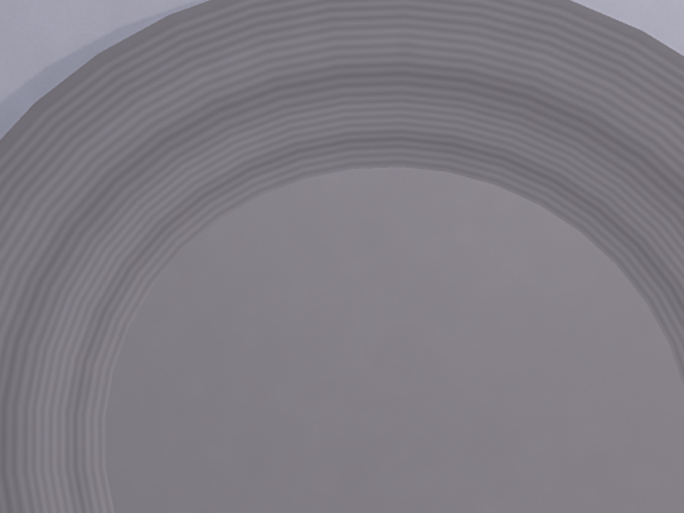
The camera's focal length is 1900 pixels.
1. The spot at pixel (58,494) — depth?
47.9 cm
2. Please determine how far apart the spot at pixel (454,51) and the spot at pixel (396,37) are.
1.7 cm
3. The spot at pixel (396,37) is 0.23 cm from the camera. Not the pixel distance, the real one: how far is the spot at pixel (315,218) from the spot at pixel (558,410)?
8.3 cm
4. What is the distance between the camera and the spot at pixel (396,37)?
That 0.23 cm doesn't fit this picture. I'd estimate 53 cm.
